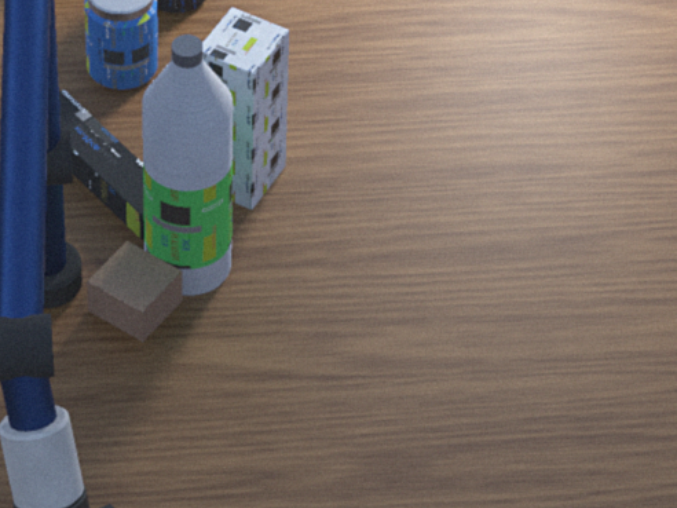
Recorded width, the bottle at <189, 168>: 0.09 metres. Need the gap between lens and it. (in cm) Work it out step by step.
Actual size ~ 9.0 cm (your figure)
Edges: (143, 165), (231, 165)
Size in the image = 231 - 143 = 88 px
Focal length ~ 3230 px
Distance from the camera = focal length * actual size / size in the image = 3230 * 9.0 / 88 = 330.3 cm
